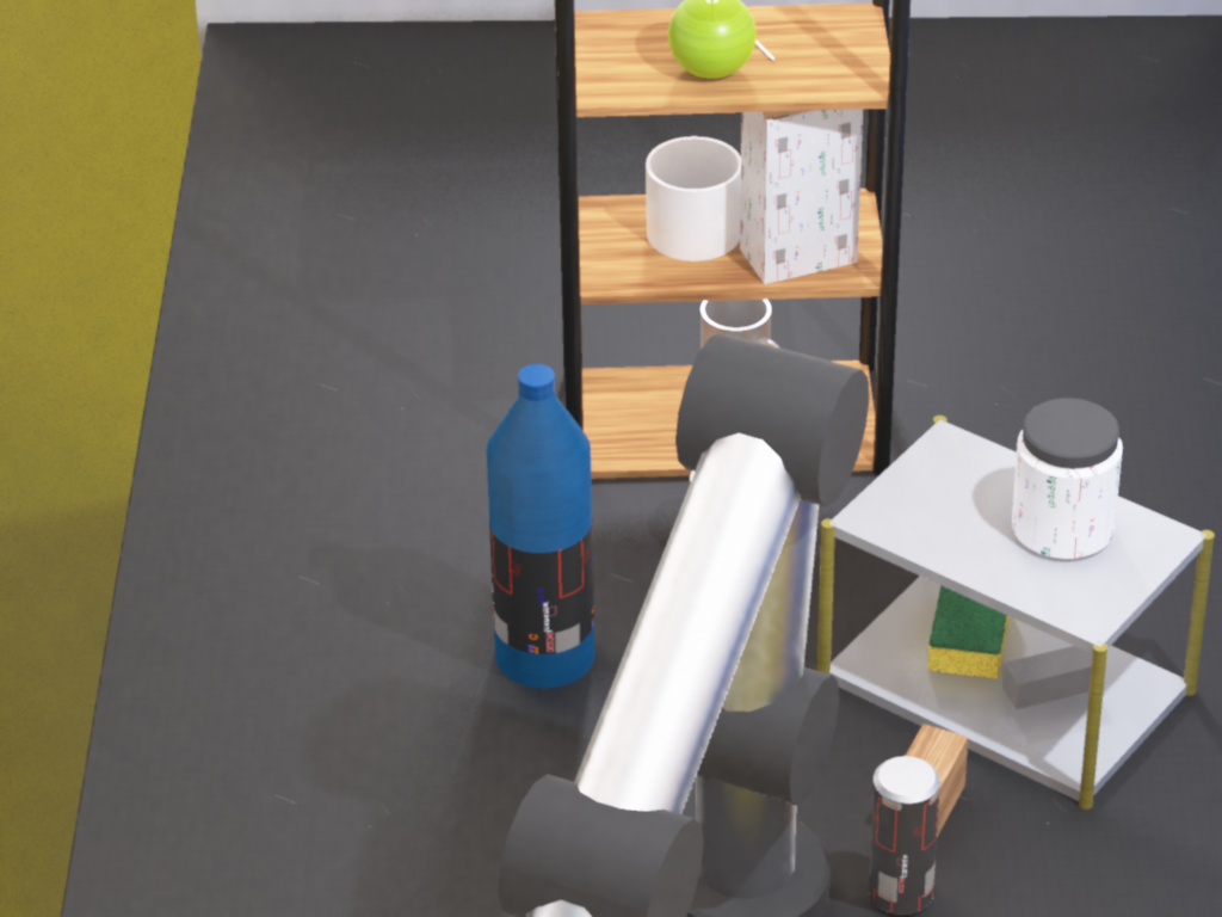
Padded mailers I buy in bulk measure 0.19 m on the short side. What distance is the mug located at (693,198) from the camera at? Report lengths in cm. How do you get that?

Physical size ≈ 8.4 cm
Edge pixels: (647, 198), (740, 198)
Apparent size = 740 - 647 = 93 px
Focal length ≈ 3750 px
Depth = focal length × physical size / apparent size = 3750 × 8.4 / 93 = 338.7 cm
